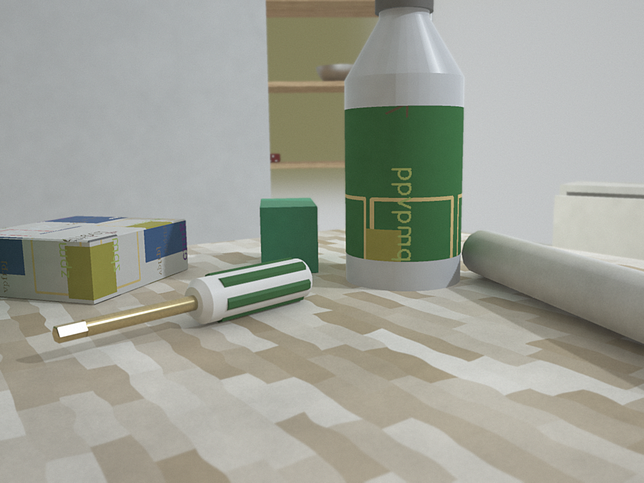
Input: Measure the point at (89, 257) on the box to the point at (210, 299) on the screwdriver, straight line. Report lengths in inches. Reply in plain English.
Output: I'd say 3 inches.
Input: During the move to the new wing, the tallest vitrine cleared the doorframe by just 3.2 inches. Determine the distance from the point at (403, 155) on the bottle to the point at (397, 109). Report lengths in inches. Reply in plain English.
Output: I get 0.9 inches.
